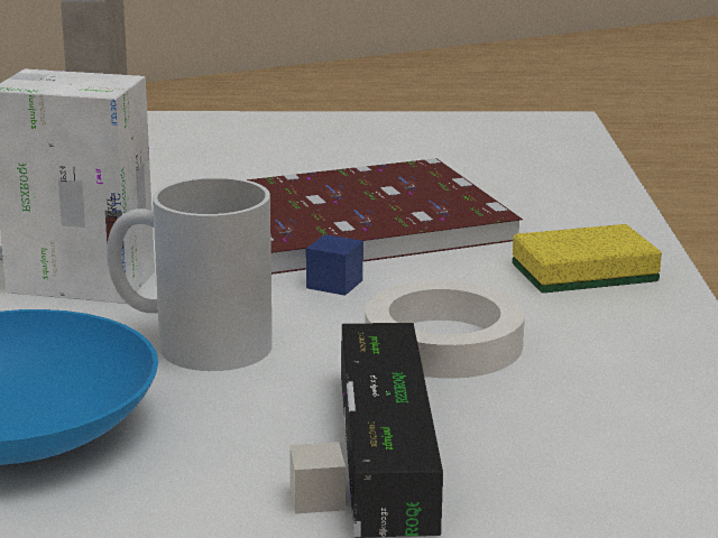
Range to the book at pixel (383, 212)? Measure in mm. 1170
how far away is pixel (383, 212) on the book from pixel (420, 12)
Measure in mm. 3799
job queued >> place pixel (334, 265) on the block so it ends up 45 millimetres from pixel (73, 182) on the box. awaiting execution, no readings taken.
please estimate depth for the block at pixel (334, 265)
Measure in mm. 1052
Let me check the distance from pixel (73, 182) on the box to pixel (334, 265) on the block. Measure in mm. 197
